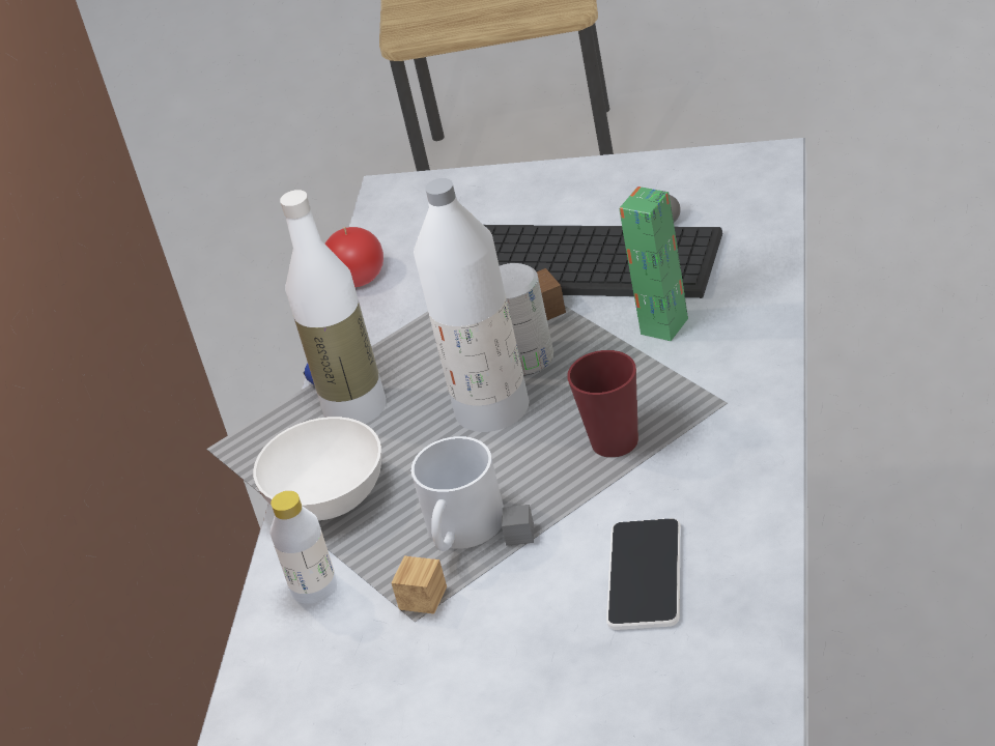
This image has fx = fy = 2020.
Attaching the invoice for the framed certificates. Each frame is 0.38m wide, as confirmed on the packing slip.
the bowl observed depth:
2.3m.
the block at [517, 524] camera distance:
2.13m.
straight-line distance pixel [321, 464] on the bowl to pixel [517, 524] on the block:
0.28m.
